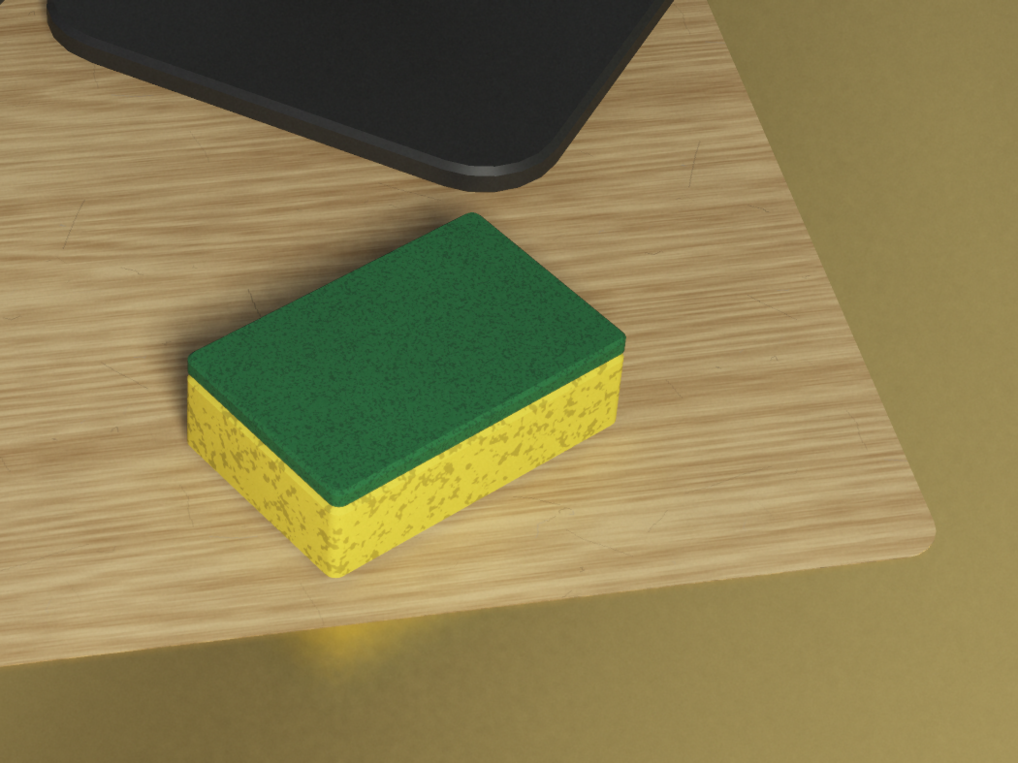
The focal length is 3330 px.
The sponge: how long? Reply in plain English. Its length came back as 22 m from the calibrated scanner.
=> It looks closer to 0.107 m, so I'd double-check that 22 m.
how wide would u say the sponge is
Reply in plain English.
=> Approximately 0.072 m.
